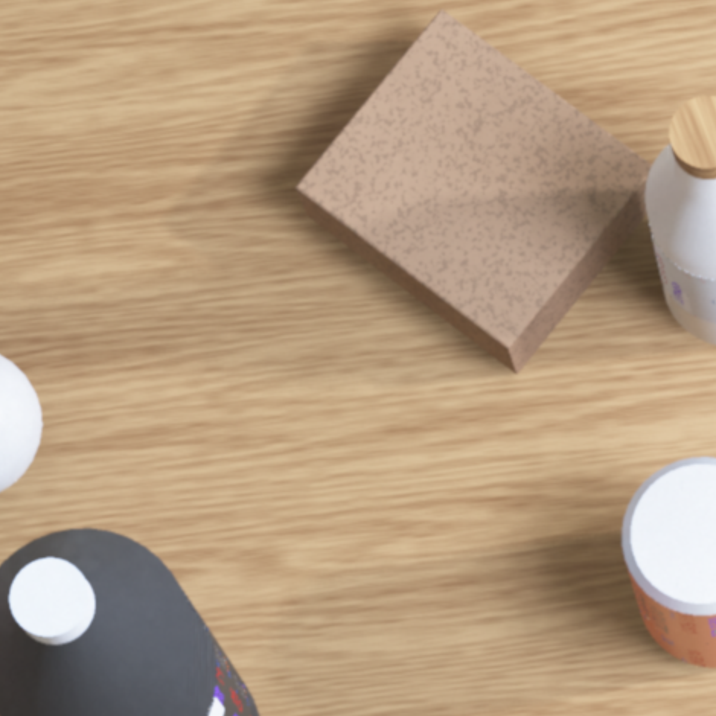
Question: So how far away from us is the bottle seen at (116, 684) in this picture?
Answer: Approximately 2.26 m.

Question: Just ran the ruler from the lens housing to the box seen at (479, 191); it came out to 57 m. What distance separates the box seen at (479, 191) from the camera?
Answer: Roughly 2.52 m. The 57 m figure must have the wrong number or unit.

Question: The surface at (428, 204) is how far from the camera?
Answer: The depth is 2.52 m.

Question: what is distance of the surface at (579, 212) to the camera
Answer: Looks like 2.51 m.

